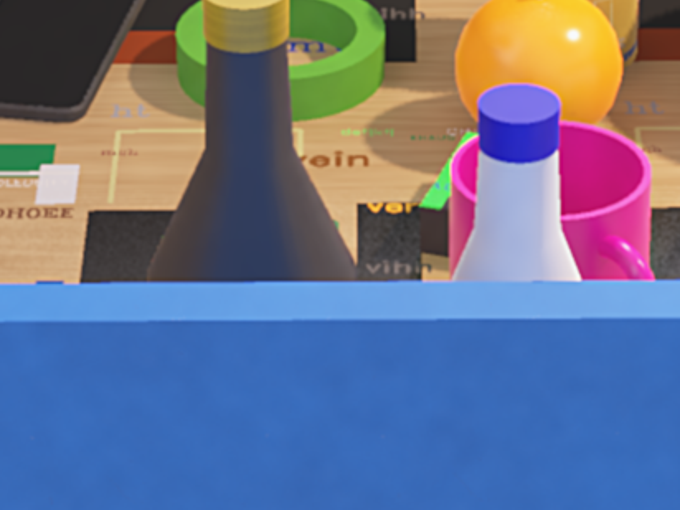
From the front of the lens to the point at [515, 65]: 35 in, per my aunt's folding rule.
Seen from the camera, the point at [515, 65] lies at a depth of 35 in.
